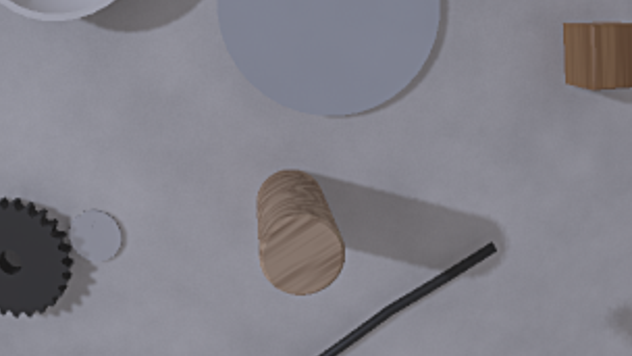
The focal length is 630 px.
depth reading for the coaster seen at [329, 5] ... 25.7 centimeters
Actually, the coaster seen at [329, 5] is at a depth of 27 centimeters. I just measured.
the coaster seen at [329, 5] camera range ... 27 centimeters
